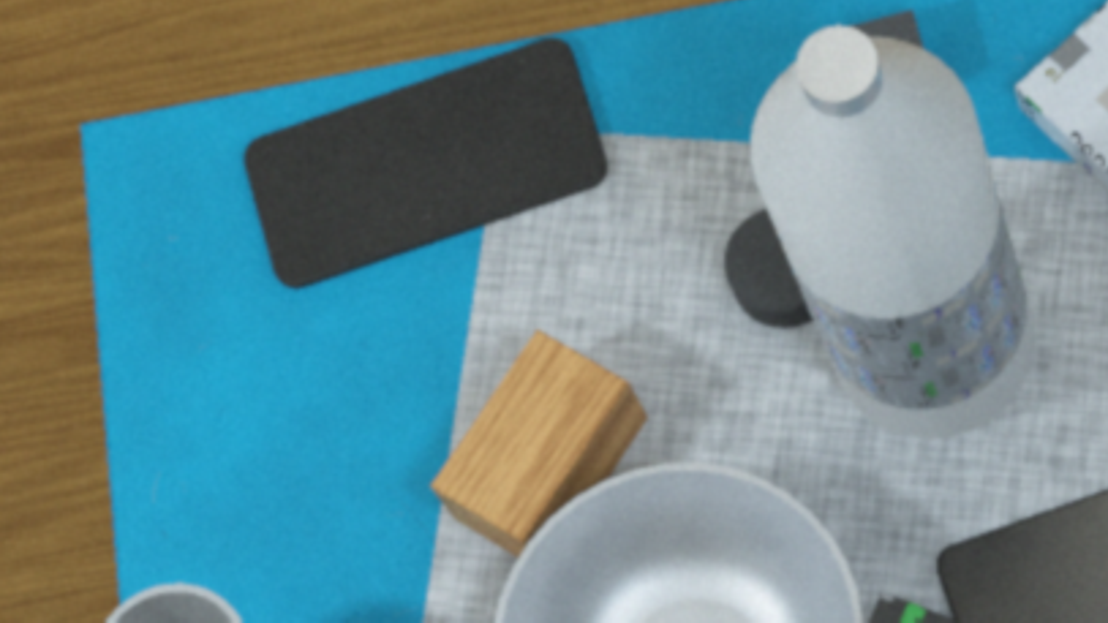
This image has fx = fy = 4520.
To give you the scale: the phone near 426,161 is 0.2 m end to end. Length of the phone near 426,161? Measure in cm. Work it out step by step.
True size ~ 20.0 cm, as given
So the length is 20.0 cm.
